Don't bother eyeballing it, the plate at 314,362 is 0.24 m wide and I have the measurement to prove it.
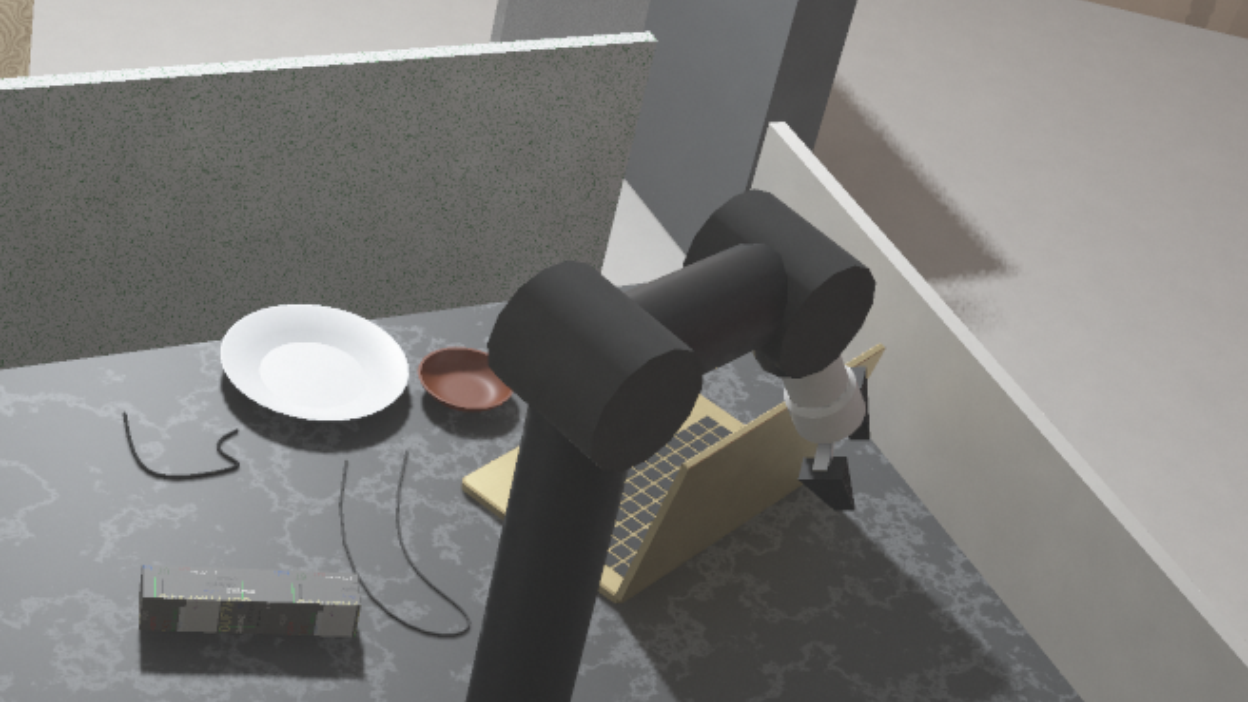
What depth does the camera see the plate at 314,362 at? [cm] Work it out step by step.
Real size = 24.0 cm (given)
Edge pixels: (223, 362), (406, 362)
Size in the image = 406 − 223 = 183 px
Focal length ≈ 2450 px
Depth = focal length × real size / size in the image = 2450 × 24.0 / 183 = 321.3 cm
